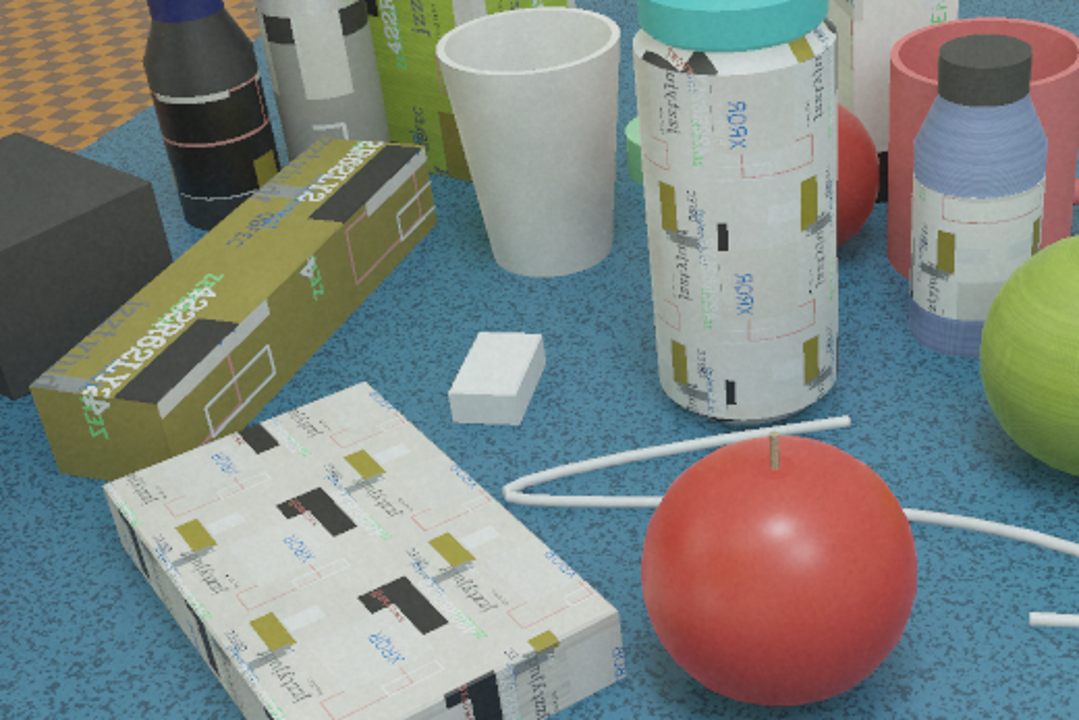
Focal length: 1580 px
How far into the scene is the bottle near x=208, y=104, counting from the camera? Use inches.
25.7
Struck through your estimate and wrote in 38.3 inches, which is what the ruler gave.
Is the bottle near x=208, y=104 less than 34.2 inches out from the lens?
No
